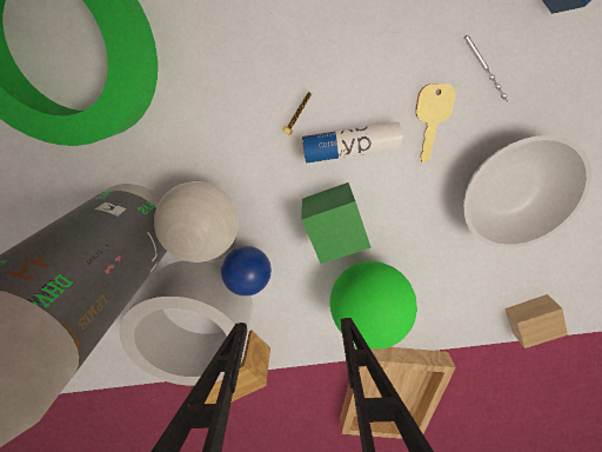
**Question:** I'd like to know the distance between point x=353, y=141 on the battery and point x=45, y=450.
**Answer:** 54.8cm.

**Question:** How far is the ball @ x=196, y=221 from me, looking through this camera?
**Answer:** 19.4cm.

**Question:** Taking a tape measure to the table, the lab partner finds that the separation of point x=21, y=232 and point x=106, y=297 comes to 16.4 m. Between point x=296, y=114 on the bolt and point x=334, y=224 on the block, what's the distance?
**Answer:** 7.8cm.

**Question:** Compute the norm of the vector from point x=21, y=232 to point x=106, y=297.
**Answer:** 16.4 m can't be right. It looks like about 16.4cm.

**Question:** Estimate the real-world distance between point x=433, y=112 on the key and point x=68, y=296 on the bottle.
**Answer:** 23.3cm.

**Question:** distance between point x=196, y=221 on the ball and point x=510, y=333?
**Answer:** 31cm.

